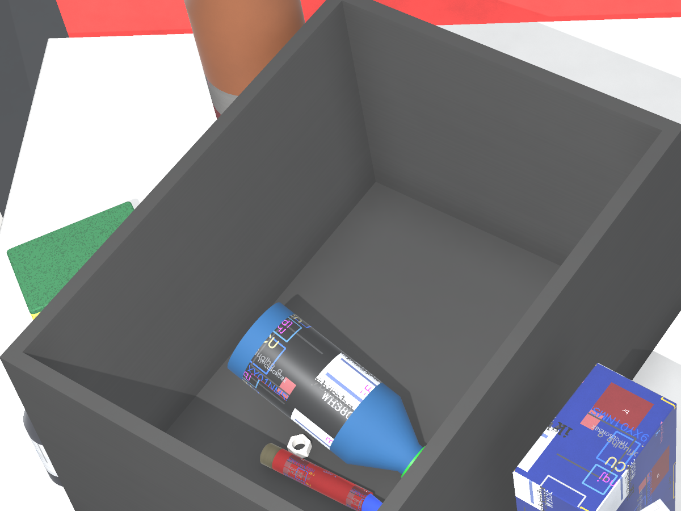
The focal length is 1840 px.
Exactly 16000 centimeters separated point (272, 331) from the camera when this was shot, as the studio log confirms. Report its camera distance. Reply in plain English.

That 16000 centimeters doesn't fit this picture. I'd estimate 138.1 centimeters.

